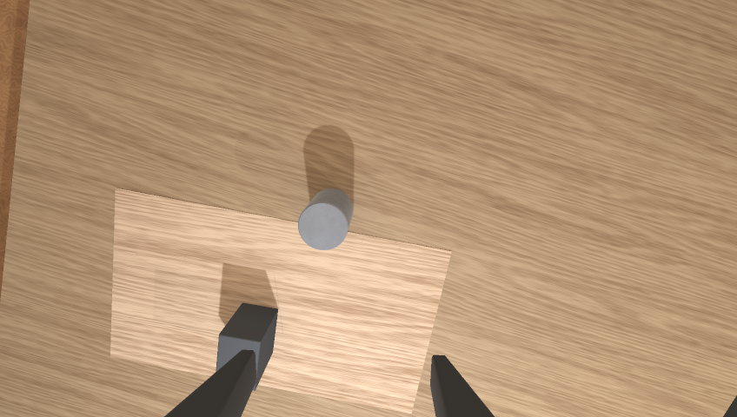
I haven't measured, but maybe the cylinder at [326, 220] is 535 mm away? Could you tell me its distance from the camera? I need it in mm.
Roughly 401 mm.

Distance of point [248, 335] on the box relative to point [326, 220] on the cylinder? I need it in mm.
Roughly 158 mm.

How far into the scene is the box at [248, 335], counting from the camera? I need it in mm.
Roughly 440 mm.

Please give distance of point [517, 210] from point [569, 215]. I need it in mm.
Roughly 59 mm.

